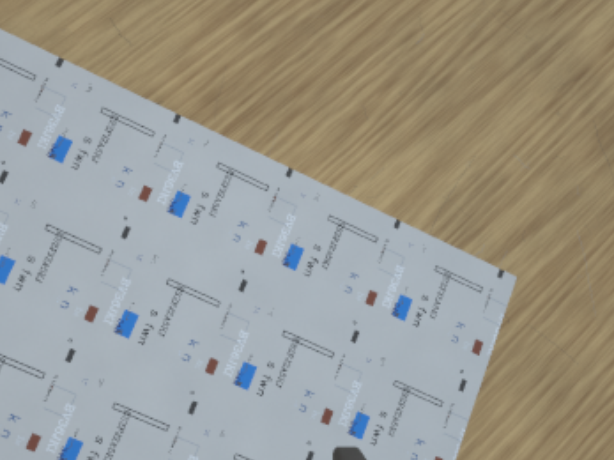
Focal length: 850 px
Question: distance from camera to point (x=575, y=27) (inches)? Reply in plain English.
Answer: It's roughly 16.7 inches from the lens.

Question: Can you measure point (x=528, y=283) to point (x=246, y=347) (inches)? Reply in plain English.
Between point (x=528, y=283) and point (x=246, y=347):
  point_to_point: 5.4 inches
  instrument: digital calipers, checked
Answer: 5.4 inches

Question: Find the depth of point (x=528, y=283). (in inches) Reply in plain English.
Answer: The depth is 15.9 inches.

